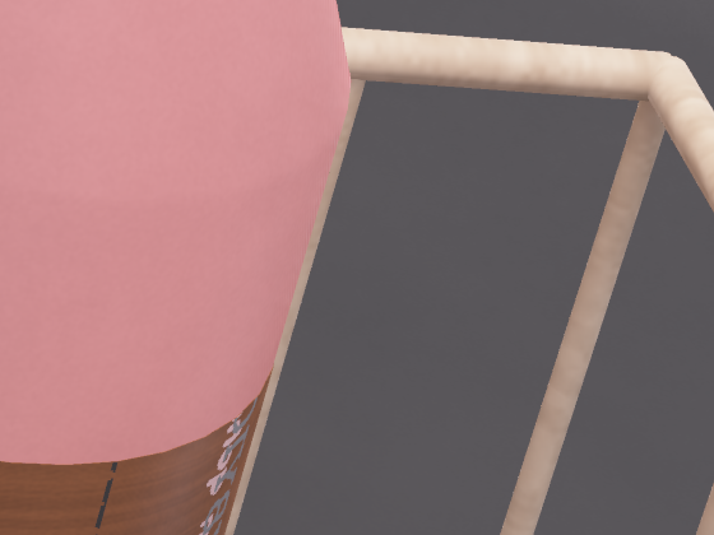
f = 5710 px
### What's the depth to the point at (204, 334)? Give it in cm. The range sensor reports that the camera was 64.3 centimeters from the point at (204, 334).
64.3 centimeters

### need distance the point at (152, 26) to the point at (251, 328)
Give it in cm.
4.6 centimeters

